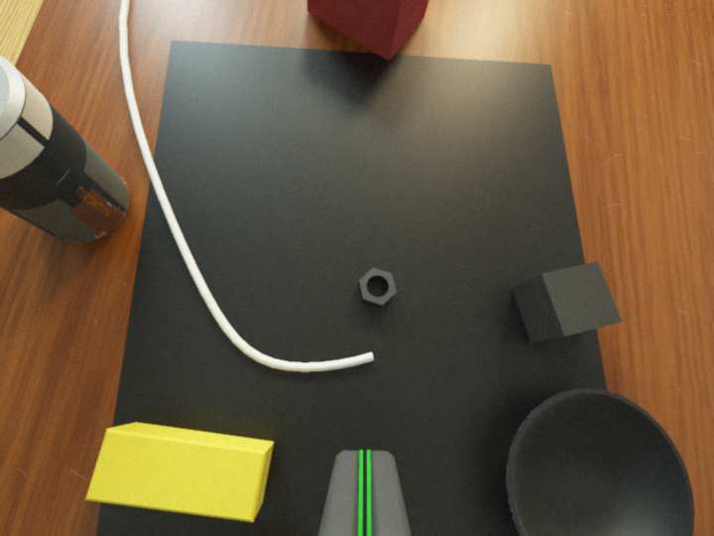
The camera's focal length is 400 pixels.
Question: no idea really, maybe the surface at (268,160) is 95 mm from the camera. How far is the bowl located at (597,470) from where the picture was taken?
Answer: 282 mm

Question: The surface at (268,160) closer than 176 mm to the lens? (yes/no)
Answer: No

